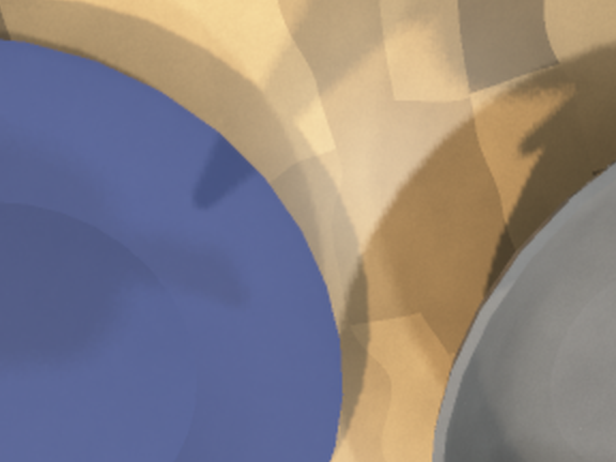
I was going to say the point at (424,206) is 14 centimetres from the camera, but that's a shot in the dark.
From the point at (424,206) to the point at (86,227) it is 9.7 centimetres.
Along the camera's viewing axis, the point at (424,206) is 19.6 centimetres out.
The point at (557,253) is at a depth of 18.9 centimetres.
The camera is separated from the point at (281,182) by 18.8 centimetres.
